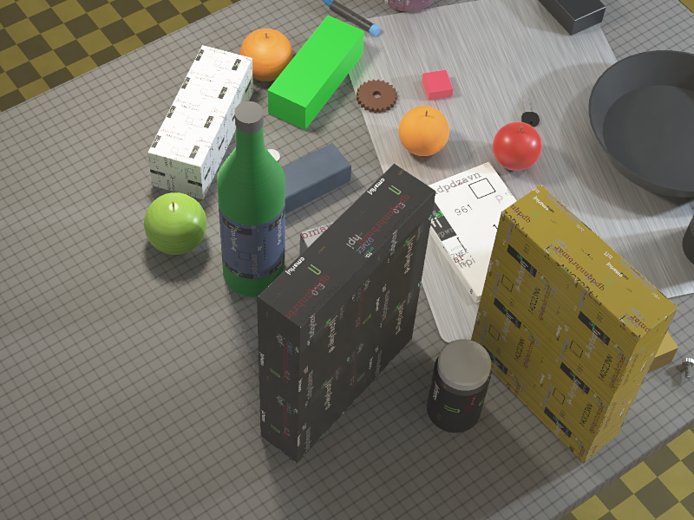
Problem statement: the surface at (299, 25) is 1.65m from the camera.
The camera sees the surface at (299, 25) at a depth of 1.65m.
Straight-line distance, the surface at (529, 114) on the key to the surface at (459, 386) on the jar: 0.44m.
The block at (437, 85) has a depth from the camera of 1.58m.
